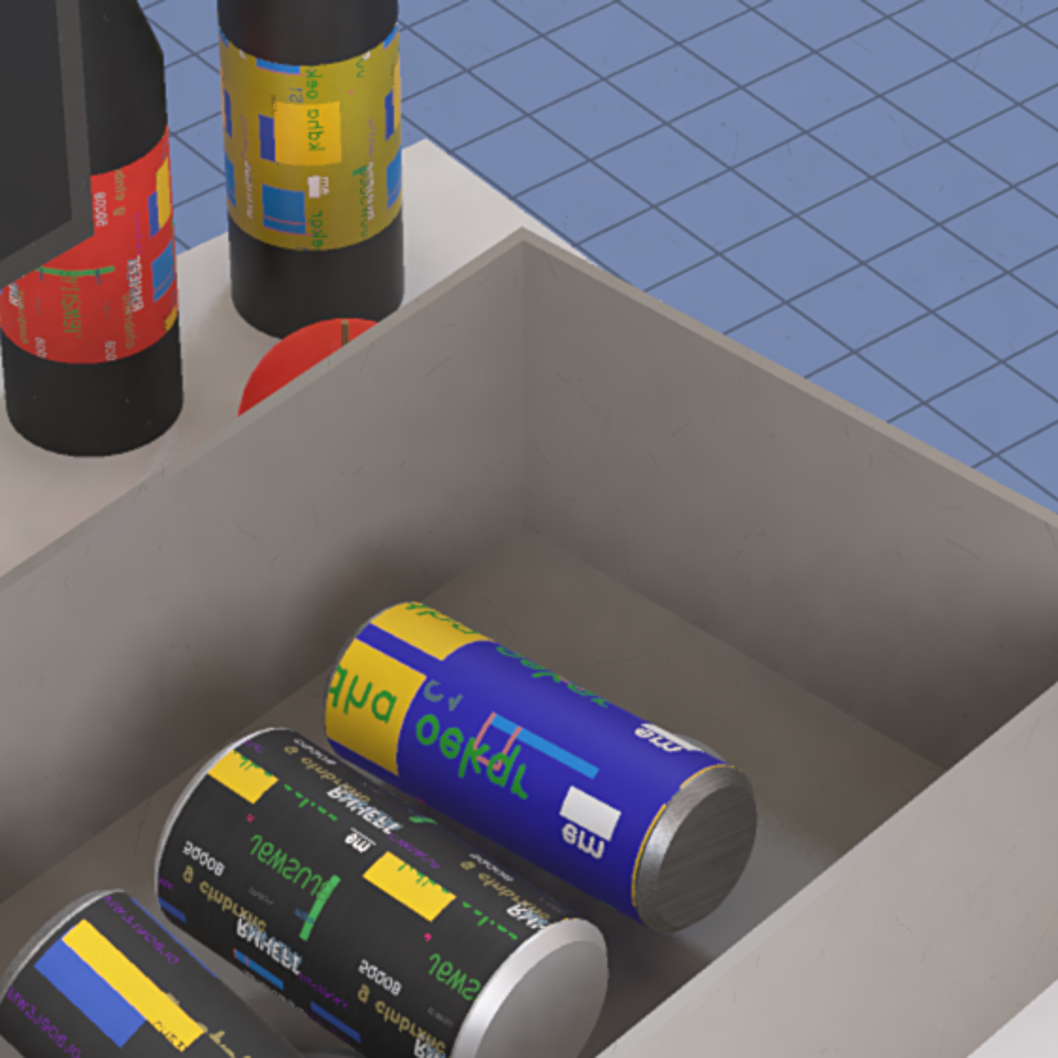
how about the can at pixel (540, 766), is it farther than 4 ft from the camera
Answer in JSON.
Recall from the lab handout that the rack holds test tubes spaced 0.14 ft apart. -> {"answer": true}
